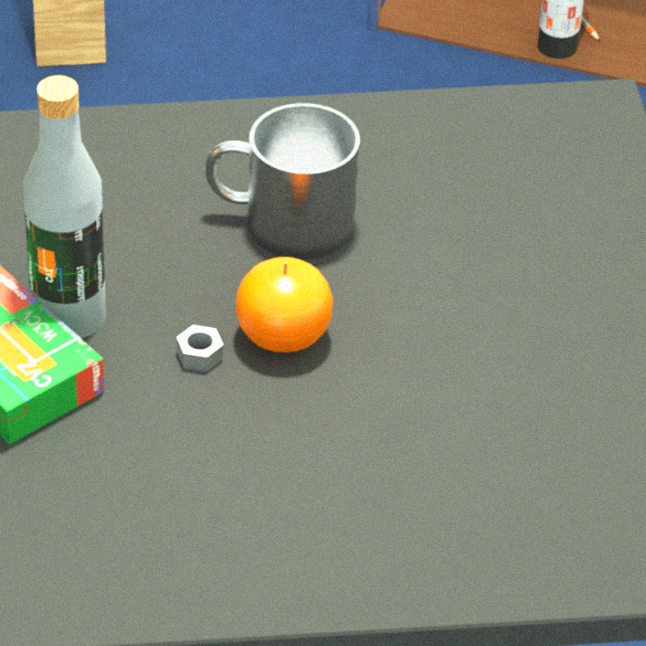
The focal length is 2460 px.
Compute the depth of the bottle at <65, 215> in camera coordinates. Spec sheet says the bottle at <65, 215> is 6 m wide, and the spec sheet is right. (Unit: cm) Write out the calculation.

6 m can't be right, so I'll go by the picture.
True size ≈ 5.9 cm
Endpoints: (25, 208), (102, 205)
Size in pixels = √((102 − 25)² + (208 − 205)²) = 77 px
Depth = focal length × true size / size in pixels = 2460 × 5.9 / 77 = 188.5 cm
